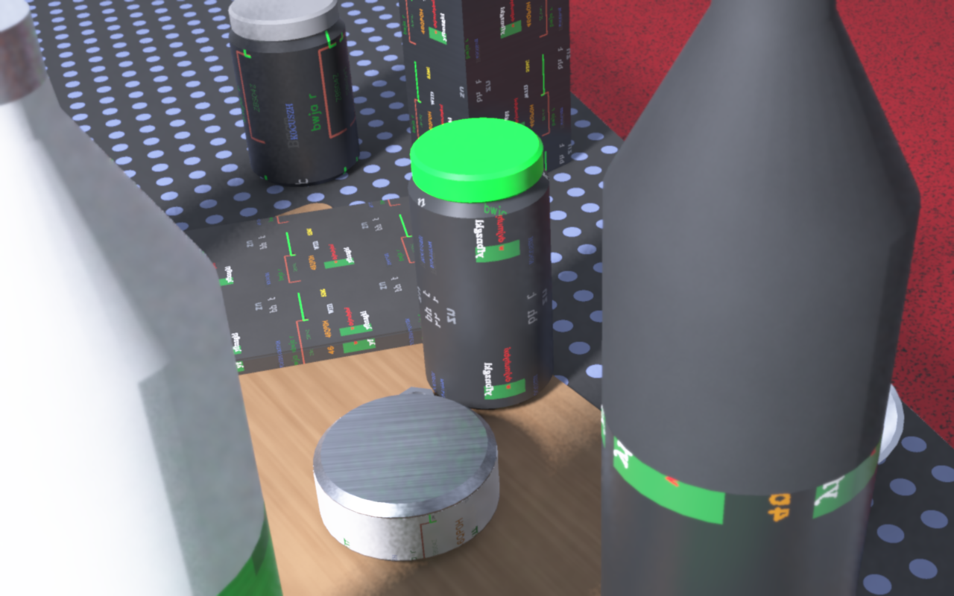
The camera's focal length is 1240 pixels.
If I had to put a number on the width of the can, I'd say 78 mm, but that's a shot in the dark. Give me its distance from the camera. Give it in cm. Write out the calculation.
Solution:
Physical span ≈ 8.2 cm
Edge pixels: (315, 484), (498, 471)
Span in the image = sqrt((498 - 315)^2 + (484 - 471)^2) = 183 px
Distance from the camera = focal length * physical span / span in the image = 1240 * 8.2 / 183 = 55.6 cm
